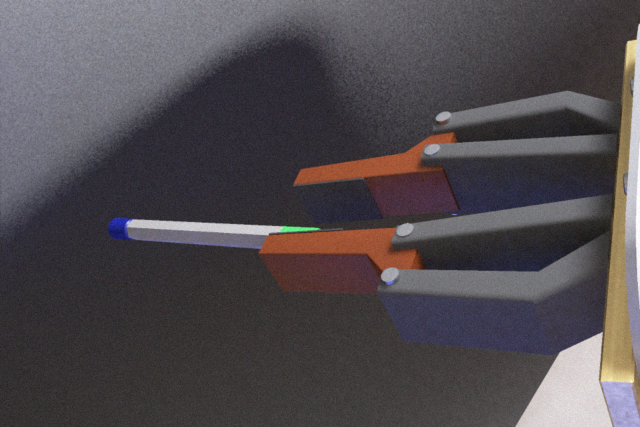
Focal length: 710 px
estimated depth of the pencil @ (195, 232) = 23.6 centimetres
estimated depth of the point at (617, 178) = 16.6 centimetres
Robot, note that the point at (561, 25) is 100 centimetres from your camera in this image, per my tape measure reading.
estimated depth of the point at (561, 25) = 100 centimetres
